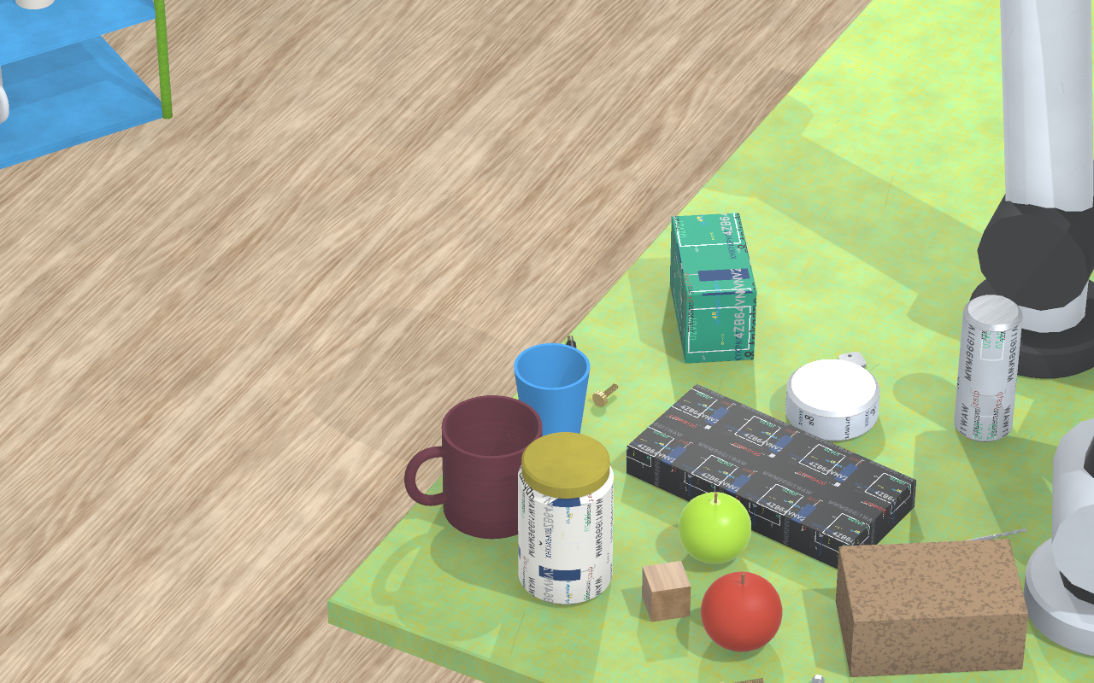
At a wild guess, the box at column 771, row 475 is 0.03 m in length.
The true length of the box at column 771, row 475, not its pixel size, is 0.24 m.
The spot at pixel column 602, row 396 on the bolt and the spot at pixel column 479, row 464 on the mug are 0.23 m apart.
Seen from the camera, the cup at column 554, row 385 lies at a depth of 3.52 m.
